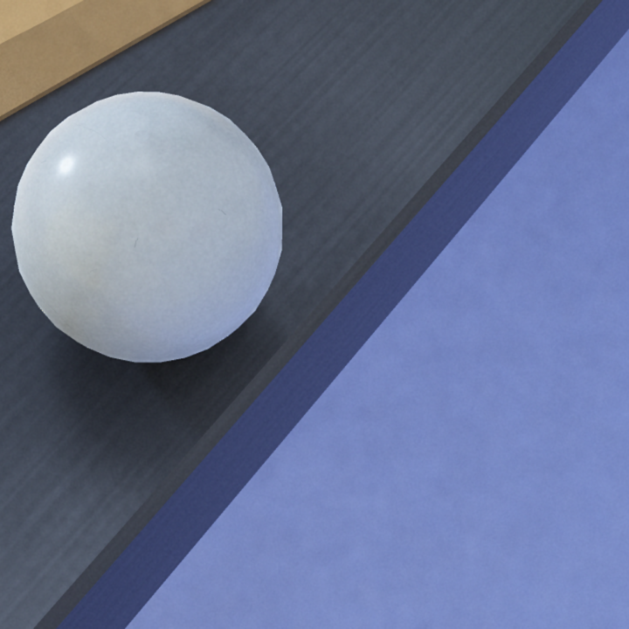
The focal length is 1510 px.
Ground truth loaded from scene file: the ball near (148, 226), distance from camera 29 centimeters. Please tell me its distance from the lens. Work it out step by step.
Distance = 29.0 cm, as given
There's nothing to calculate: the depth is 29.0 cm.
